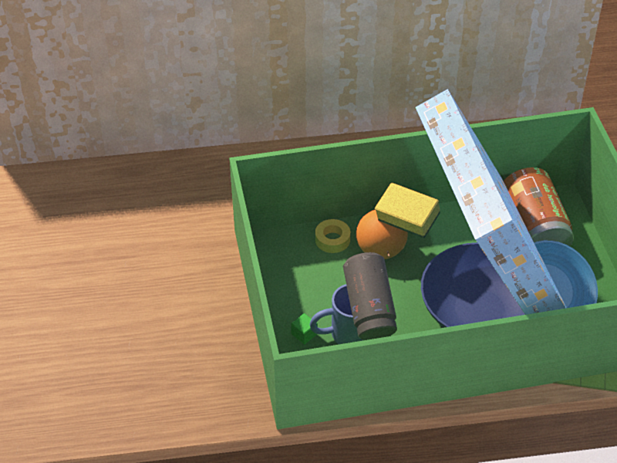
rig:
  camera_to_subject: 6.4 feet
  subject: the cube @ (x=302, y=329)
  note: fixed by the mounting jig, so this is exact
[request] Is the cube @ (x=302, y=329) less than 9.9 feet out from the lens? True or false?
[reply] True
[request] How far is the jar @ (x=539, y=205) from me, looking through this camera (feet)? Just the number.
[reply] 6.7
